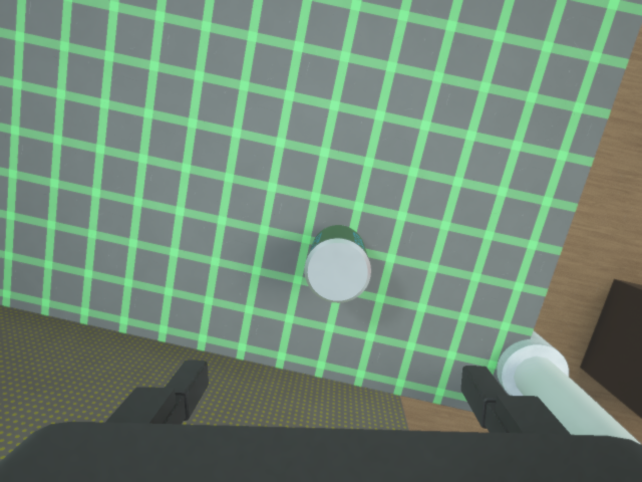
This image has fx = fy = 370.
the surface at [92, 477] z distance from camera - 7.1 cm.
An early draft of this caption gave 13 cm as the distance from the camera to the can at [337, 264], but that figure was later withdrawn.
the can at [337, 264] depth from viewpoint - 41 cm.
